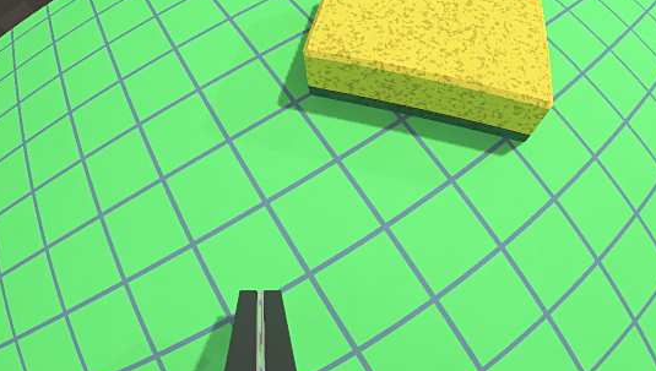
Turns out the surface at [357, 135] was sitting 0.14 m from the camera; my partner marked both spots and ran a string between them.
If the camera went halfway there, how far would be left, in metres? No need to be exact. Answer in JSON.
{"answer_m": 0.07}

